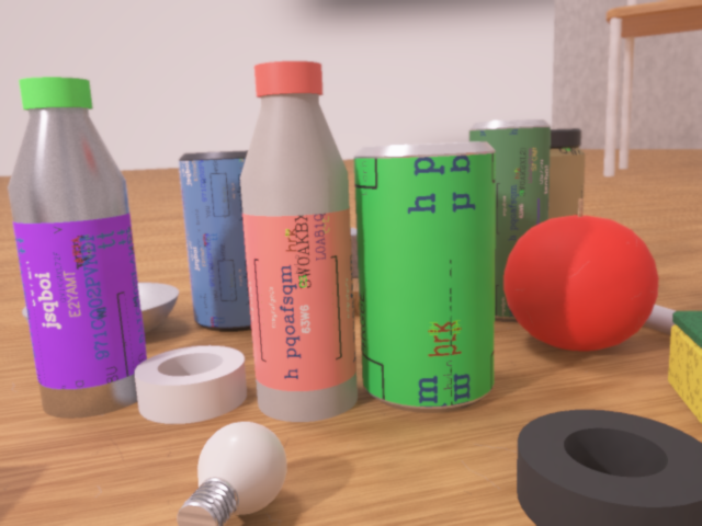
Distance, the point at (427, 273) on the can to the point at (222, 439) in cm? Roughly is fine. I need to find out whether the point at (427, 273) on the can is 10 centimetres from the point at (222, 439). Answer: 11 centimetres.
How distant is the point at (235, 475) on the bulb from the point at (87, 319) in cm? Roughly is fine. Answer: 13 centimetres.
